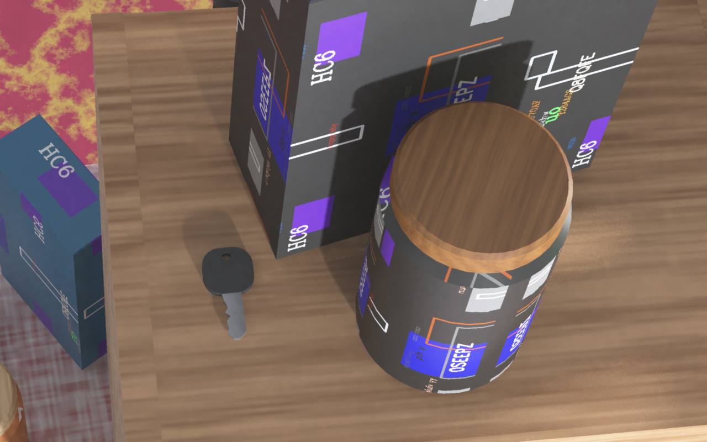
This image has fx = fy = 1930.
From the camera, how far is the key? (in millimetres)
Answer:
848 millimeters
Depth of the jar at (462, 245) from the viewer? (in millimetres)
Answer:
724 millimeters
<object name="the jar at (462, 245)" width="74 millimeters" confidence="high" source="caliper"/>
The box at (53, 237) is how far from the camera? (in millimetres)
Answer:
1118 millimeters
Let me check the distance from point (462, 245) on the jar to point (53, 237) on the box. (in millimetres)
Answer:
451 millimeters
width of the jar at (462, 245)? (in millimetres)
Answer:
74 millimeters
